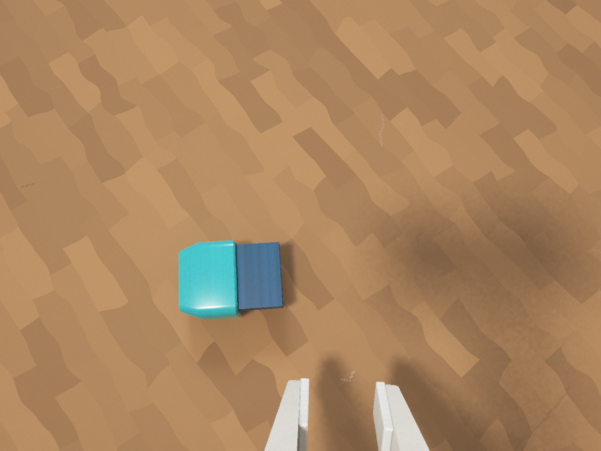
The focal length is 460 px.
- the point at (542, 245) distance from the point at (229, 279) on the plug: 11.4 cm
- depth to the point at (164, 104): 18.2 cm
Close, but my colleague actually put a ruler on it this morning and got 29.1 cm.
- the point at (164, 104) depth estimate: 29.1 cm
